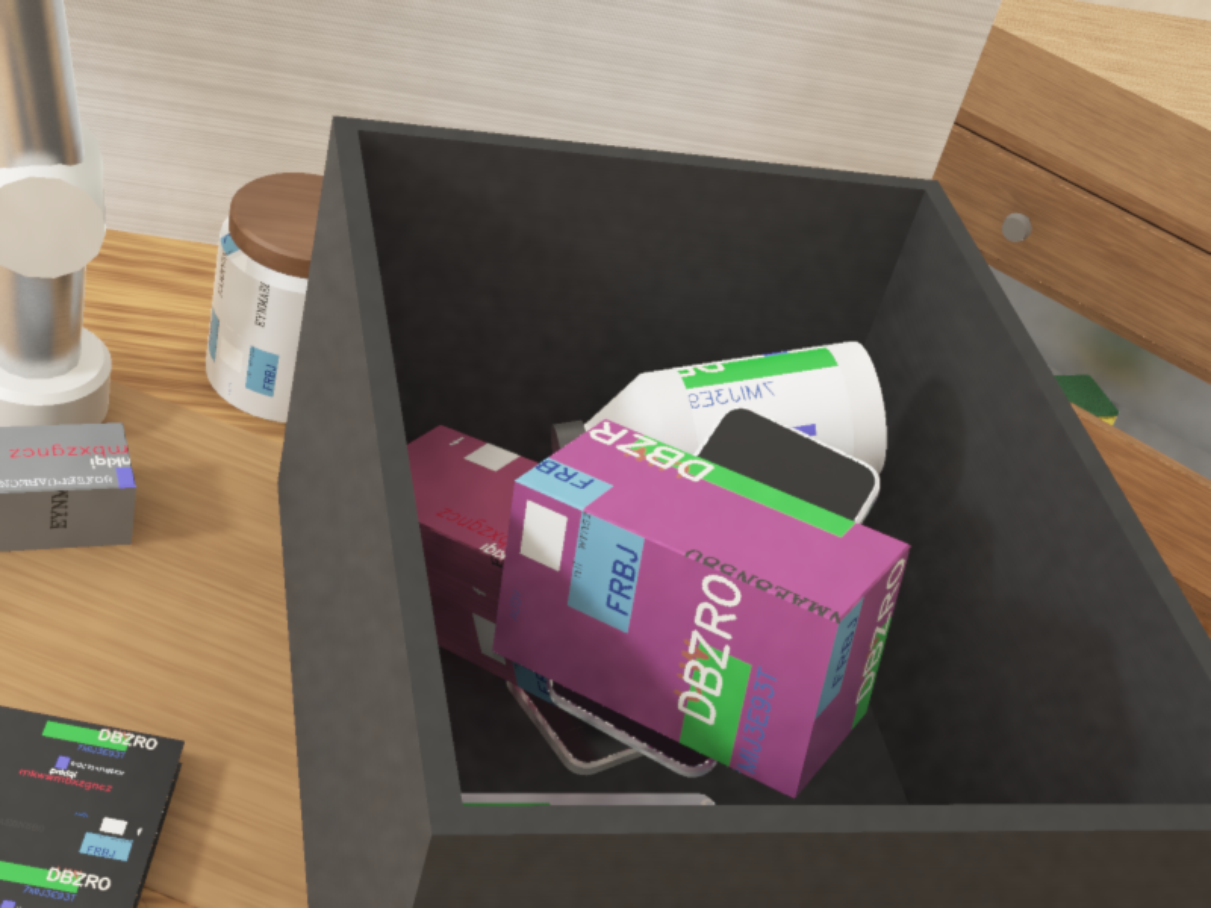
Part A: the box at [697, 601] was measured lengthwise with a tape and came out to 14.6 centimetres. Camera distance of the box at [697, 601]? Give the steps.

Physical span ≈ 14.6 cm (your figure)
Edges: (509, 528), (873, 680)
Span in the image = √((873 - 509)² + (680 - 528)²) = 394 px
Focal length ≈ 1800 px
Distance = focal length × physical span / span in the image = 1800 × 14.6 / 394 = 66.7 cm
